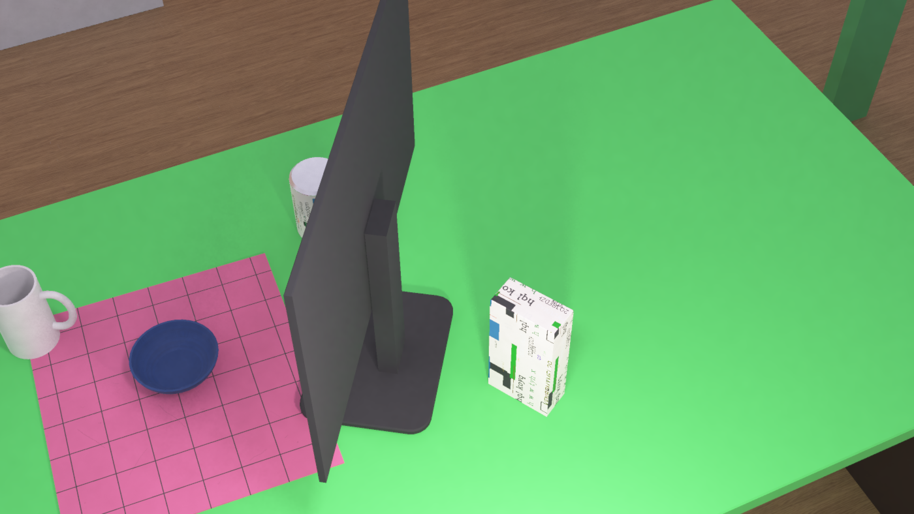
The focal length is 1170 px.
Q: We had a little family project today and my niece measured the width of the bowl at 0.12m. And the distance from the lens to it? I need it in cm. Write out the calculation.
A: Physical size ~ 12.0 cm (your figure)
Opposite edges: (134, 376), (214, 336)
Apparent size = sqrt((214 - 134)**2 + (376 - 336)**2) = 89 px
Depth = focal length * physical size / apparent size = 1170 * 12.0 / 89 = 157.8 cm
